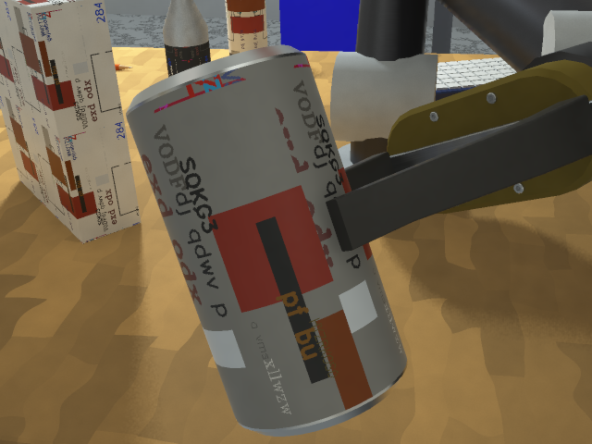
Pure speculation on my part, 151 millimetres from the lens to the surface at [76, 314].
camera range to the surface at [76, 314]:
516 millimetres
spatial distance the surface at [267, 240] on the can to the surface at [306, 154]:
30 millimetres
